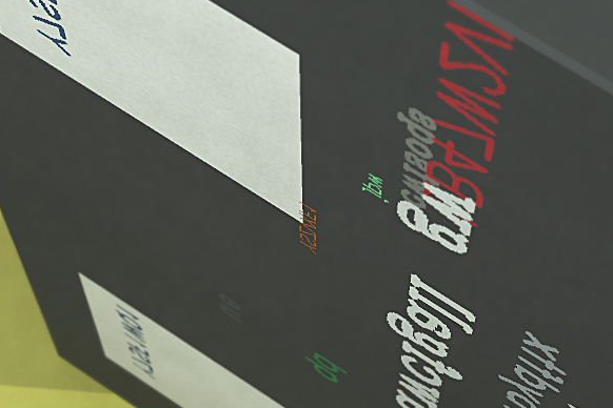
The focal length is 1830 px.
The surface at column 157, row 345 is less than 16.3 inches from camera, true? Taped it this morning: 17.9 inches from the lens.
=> No
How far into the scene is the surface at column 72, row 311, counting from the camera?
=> 18.9 inches
